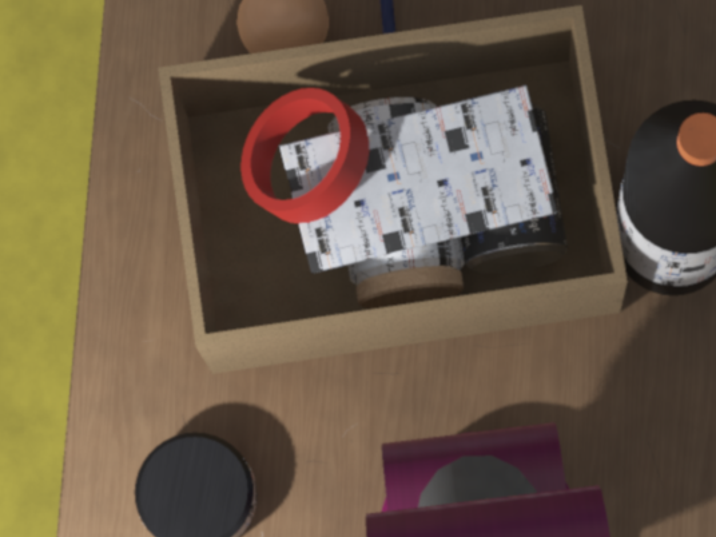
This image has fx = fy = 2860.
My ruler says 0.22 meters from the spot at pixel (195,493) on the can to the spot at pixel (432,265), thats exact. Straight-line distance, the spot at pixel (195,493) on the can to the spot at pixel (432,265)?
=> 0.22 meters.
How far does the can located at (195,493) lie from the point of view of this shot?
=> 1.92 meters.
